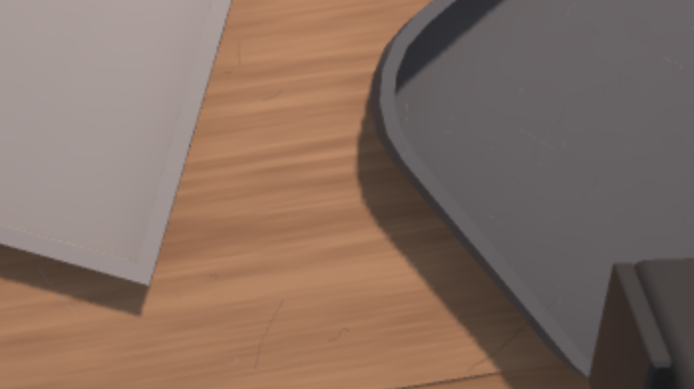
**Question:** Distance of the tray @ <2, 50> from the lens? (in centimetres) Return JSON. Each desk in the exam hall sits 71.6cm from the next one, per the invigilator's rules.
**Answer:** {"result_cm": 31.4}

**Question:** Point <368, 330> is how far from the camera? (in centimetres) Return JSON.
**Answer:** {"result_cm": 33.1}

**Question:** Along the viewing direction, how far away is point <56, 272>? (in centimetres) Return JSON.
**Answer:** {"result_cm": 32.1}

